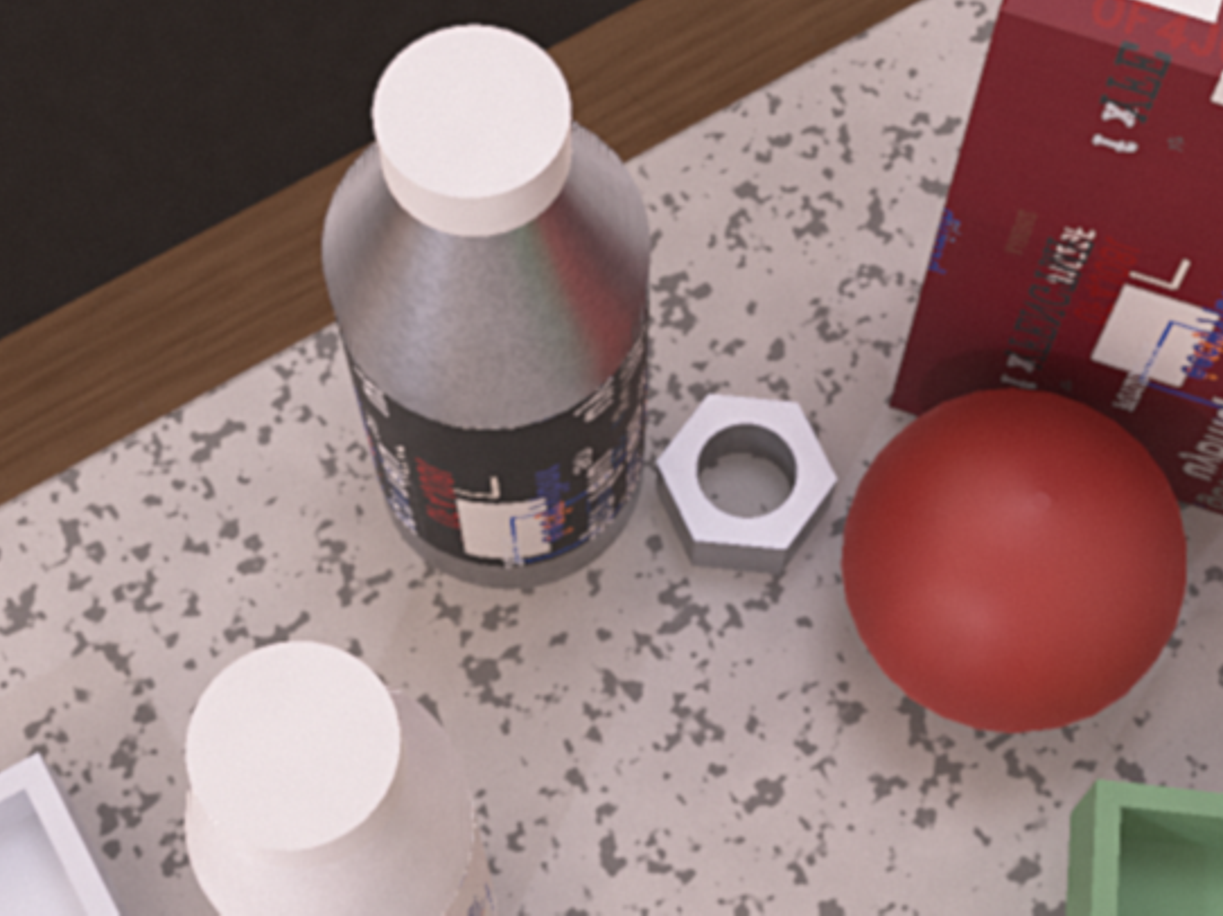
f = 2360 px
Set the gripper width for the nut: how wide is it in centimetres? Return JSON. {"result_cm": 3.5}
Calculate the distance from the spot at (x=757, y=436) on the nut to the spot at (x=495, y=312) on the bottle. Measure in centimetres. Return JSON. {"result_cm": 12.2}
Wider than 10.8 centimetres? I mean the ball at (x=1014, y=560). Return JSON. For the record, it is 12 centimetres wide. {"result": true}
